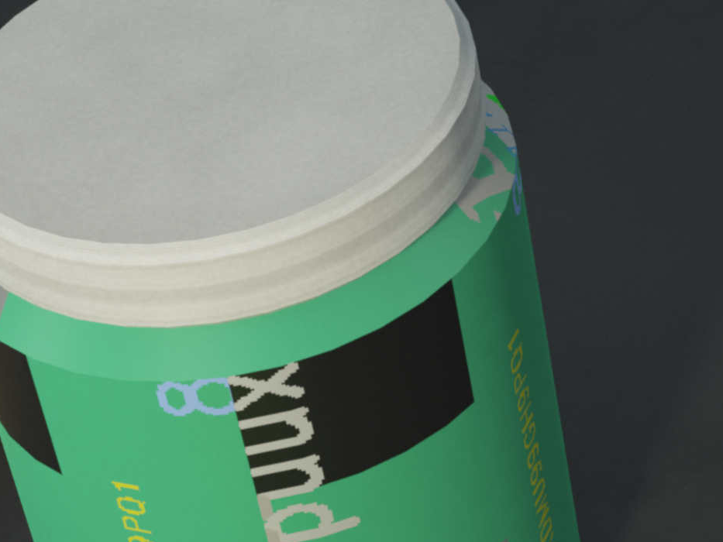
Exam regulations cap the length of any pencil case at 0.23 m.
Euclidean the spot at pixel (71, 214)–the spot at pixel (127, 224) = 0.009 m
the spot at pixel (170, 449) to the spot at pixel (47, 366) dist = 0.021 m
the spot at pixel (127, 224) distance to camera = 0.408 m
